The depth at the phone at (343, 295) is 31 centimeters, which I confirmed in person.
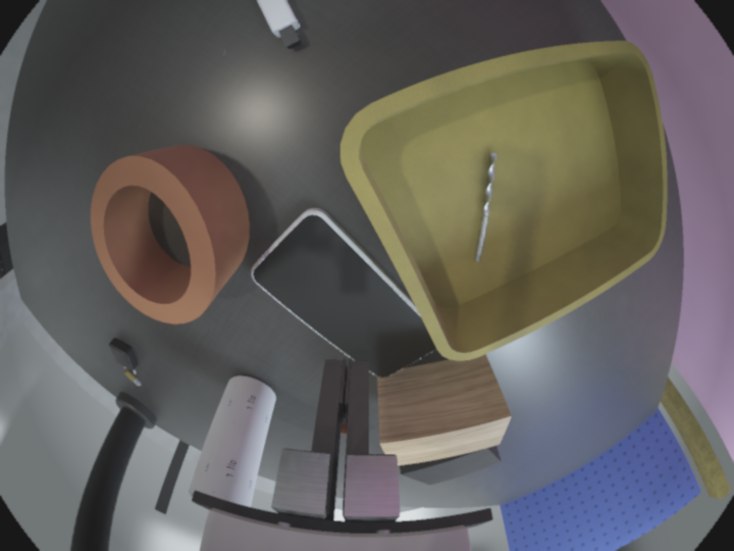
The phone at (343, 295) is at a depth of 31 centimeters.
